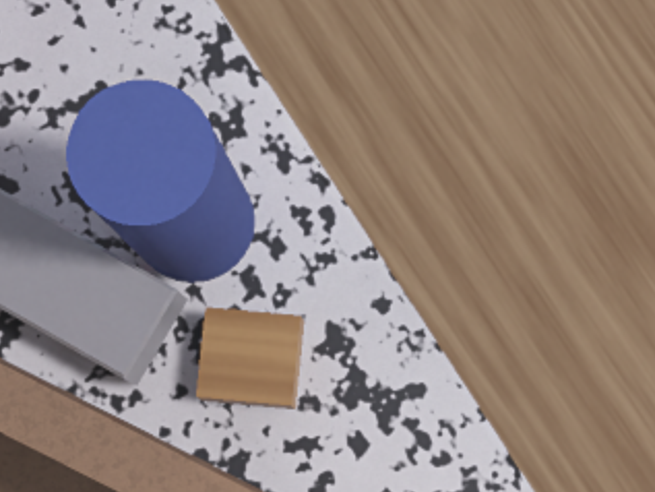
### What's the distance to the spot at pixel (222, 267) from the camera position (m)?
0.453

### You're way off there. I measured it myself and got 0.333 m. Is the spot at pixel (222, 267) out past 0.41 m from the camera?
Nope.

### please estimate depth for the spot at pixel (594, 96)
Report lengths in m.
0.902

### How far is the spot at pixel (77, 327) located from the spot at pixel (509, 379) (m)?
0.574

